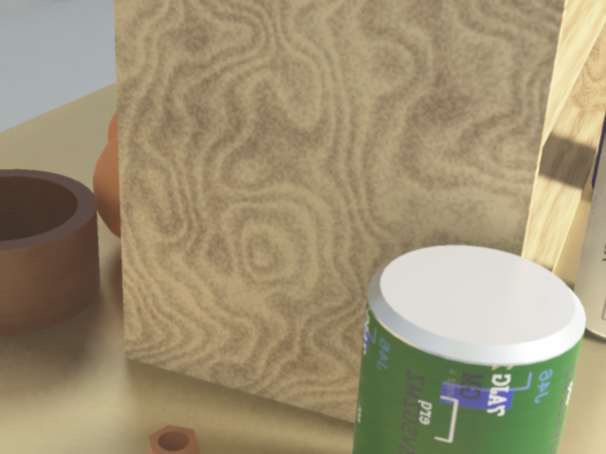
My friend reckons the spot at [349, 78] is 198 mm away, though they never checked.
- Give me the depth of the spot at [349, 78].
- Somewhere near 388 mm.
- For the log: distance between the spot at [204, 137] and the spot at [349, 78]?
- I get 71 mm.
